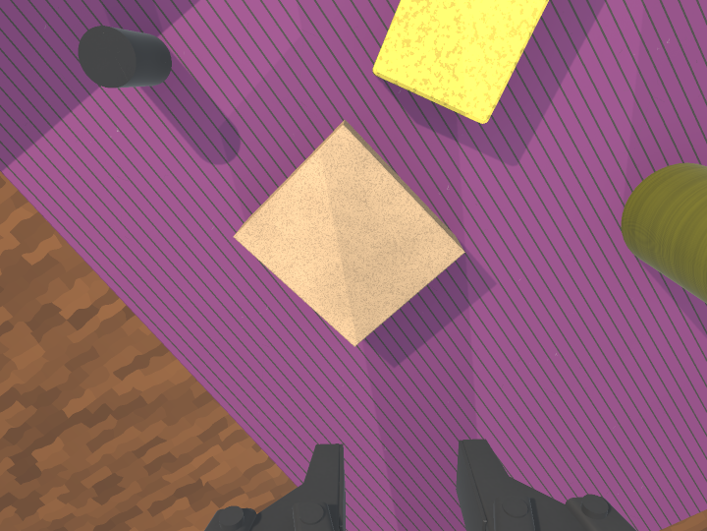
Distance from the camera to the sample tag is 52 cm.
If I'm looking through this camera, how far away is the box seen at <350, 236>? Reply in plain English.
Roughly 31.3 cm.
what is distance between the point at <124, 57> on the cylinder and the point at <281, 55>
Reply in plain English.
9.1 cm or so.
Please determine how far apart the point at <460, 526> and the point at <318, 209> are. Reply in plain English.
roughly 31.5 cm
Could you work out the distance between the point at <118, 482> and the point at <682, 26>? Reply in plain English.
roughly 163.1 cm
